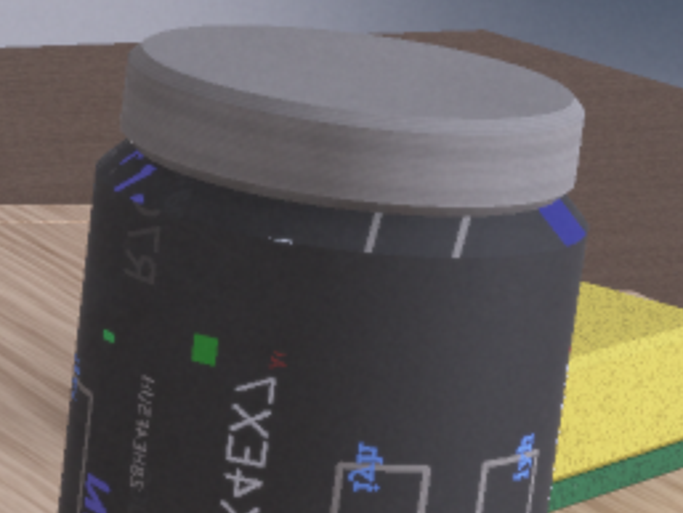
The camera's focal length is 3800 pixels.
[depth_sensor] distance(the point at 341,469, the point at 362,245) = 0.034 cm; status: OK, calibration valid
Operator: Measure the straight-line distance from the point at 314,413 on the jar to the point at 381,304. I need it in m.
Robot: 0.019 m
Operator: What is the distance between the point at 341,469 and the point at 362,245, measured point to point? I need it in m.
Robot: That 0.034 cm doesn't fit this picture. I'd estimate 0.034 m.
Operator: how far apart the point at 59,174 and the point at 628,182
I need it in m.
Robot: 0.966 m
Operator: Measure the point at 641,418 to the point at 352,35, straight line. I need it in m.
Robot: 0.18 m
